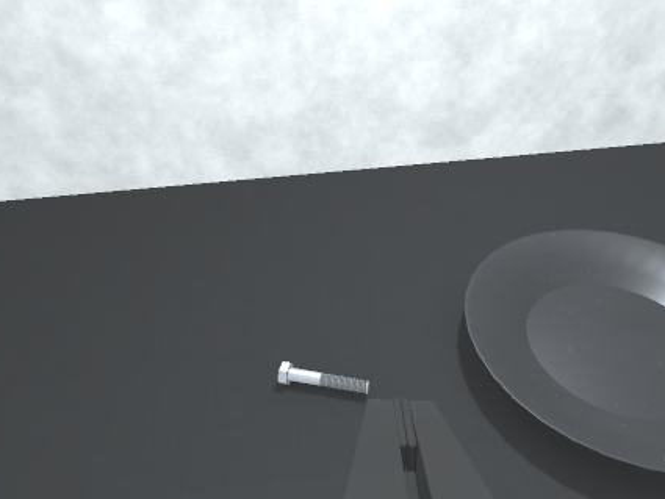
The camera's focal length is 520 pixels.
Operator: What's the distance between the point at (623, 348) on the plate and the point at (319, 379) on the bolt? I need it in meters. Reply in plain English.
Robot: About 0.195 m, straight-line.
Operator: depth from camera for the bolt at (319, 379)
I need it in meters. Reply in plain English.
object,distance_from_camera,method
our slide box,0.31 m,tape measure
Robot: That's 0.311 m.
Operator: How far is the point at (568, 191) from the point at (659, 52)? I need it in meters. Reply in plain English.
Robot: approx 0.442 m
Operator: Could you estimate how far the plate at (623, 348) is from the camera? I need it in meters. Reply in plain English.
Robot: I'd say 0.323 m.
